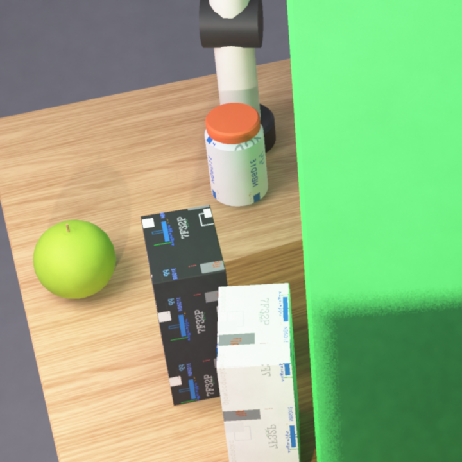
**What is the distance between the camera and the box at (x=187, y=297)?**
119.3 cm

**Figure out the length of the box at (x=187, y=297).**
18.4 cm

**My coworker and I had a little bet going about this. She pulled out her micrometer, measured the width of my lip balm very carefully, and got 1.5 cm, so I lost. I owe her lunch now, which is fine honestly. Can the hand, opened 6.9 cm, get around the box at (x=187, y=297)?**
yep

